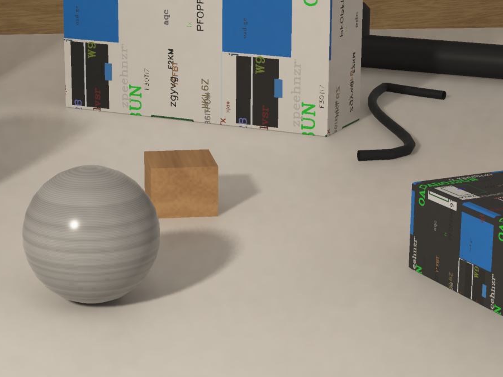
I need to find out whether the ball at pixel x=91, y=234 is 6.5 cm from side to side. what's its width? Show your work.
Depth ≈ 59.5 cm
Opposite edges: (22, 234), (159, 234)
Size in the image = 159 − 22 = 137 px
Focal length ≈ 1450 px
Physical size = depth × size in the image ÷ focal length = 59.5 × 137 ÷ 1450 = 5.6 cm
